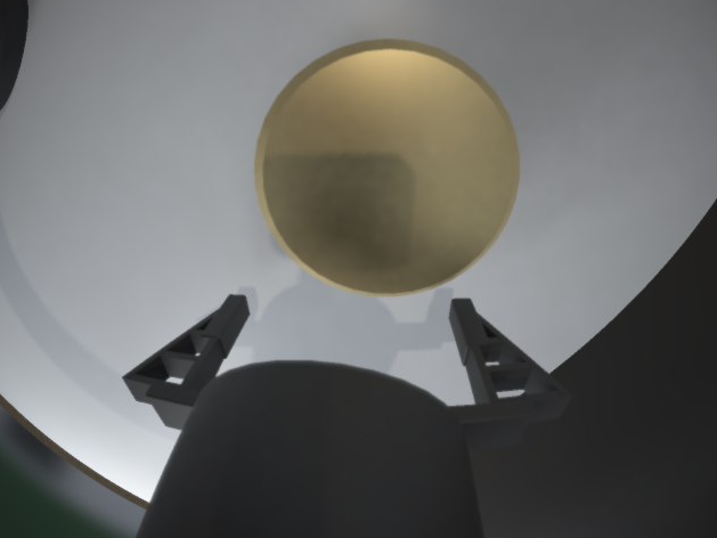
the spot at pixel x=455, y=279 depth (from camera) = 0.148 meters.
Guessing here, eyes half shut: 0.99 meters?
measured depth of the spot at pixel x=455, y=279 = 0.148 meters.
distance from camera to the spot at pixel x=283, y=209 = 0.096 meters.
